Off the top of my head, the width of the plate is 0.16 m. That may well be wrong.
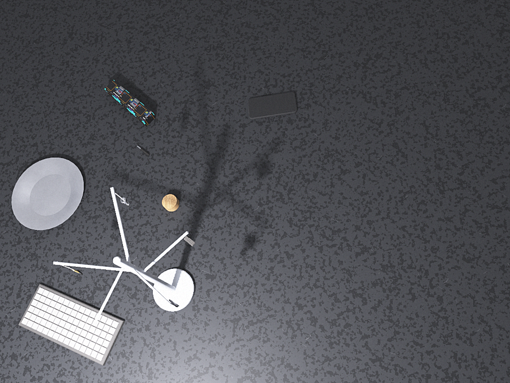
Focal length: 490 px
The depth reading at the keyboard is 1.43 m.
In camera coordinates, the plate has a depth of 1.61 m.
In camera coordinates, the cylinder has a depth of 1.5 m.
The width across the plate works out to 0.25 m.
